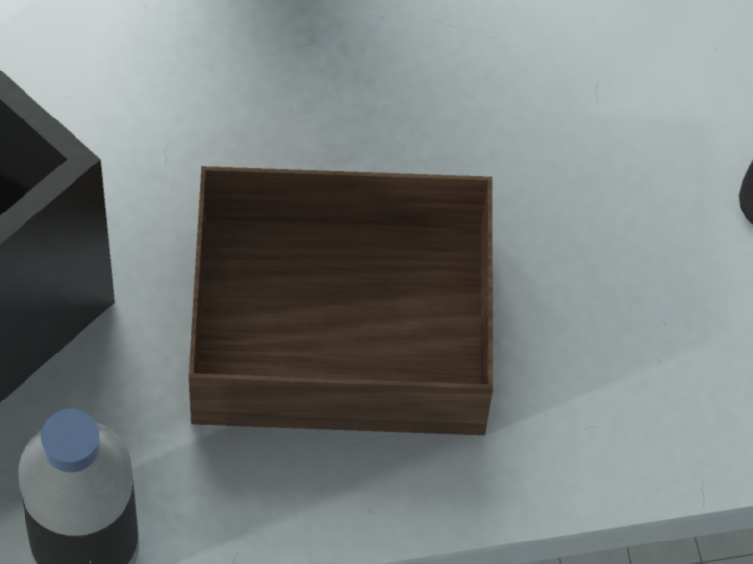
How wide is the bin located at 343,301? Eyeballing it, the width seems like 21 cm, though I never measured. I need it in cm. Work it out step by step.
Distance from the camera ~ 159.4 cm
Edges: (194, 295), (492, 306)
Size in pixels = sqrt((492 - 194)**2 + (306 - 295)**2) = 298 px
Focal length ~ 2780 px
Real size = distance from the camera * size in pixels / focal length = 159.4 * 298 / 2780 = 17.1 cm
